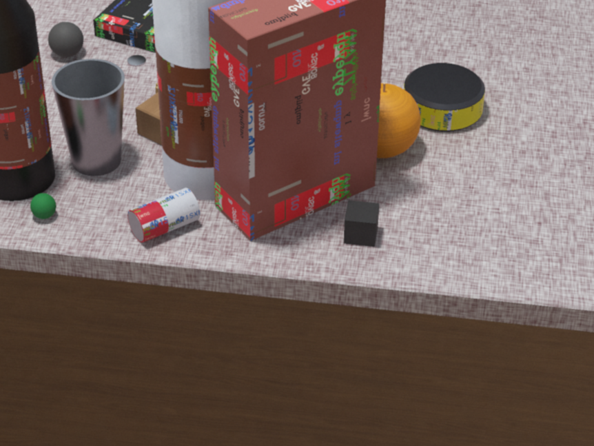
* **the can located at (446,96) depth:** 1.42m
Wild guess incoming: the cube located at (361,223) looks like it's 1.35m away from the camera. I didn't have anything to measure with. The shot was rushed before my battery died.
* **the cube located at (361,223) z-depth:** 1.27m
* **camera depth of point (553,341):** 2.25m
